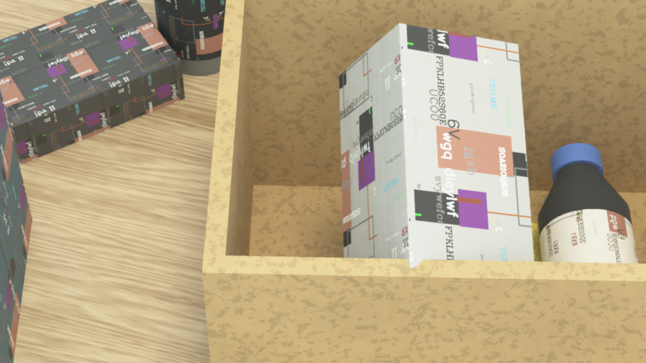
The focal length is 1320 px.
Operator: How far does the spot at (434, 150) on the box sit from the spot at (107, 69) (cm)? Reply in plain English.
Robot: 31.2 centimeters or so.
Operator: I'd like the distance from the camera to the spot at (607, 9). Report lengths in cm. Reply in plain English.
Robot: Looks like 72.5 centimeters.
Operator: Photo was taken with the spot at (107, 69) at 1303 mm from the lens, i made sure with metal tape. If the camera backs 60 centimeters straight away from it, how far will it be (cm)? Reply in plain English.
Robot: Going by the figure you gave, it's 190.3 centimeters.
